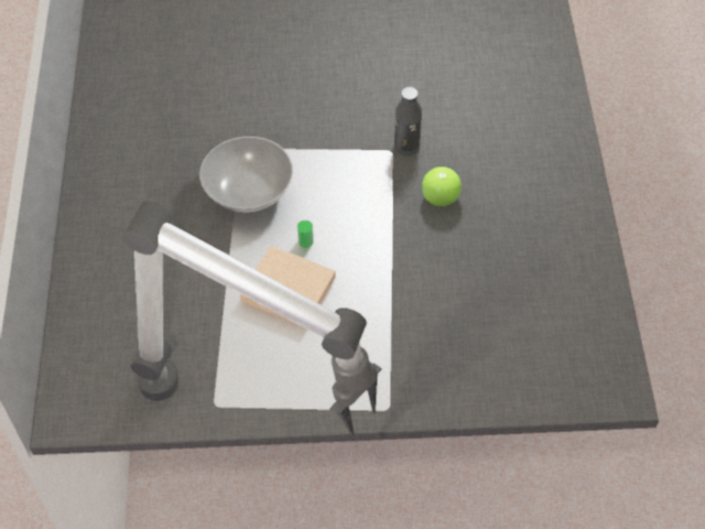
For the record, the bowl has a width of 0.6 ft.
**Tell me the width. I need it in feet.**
0.6 ft

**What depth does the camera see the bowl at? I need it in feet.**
8 ft

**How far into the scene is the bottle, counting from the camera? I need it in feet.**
7.8 ft

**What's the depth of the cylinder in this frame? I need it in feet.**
7.5 ft

